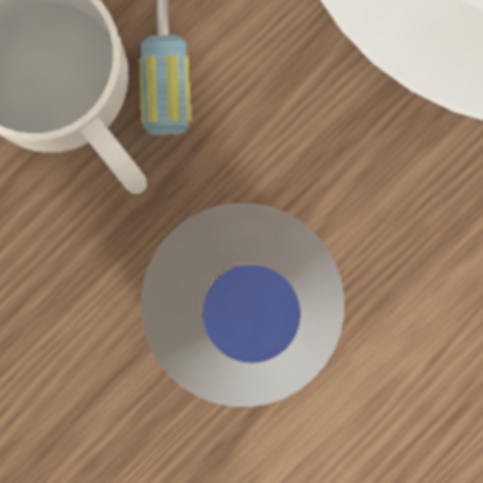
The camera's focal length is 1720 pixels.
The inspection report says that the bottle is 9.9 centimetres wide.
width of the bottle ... 9.9 centimetres
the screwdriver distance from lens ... 108 centimetres
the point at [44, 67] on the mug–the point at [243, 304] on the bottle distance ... 43.6 centimetres
